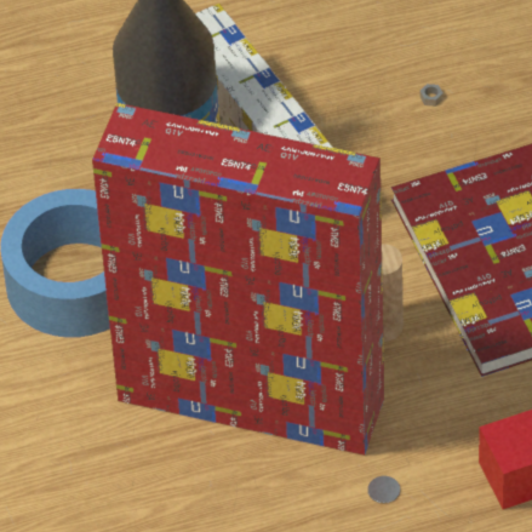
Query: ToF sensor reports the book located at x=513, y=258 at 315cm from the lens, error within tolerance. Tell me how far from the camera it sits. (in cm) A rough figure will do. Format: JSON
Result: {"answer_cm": 315}
